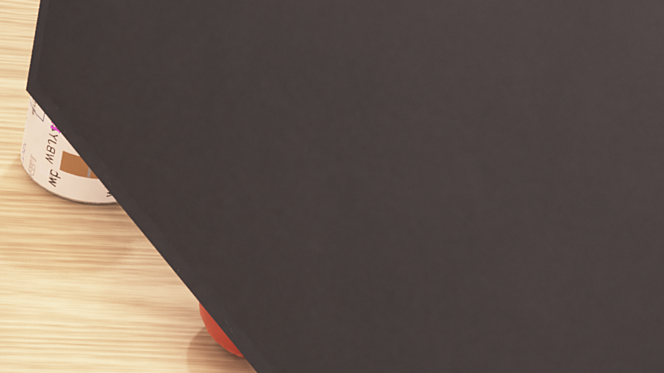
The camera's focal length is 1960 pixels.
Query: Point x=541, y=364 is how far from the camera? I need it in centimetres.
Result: 65.7 cm
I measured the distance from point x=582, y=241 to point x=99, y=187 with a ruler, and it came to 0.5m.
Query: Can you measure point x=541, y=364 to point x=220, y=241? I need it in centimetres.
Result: 21.6 cm
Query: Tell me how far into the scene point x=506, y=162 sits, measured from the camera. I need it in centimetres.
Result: 71.1 cm
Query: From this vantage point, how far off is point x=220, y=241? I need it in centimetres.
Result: 88.4 cm
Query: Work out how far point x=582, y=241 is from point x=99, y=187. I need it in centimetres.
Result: 50 cm
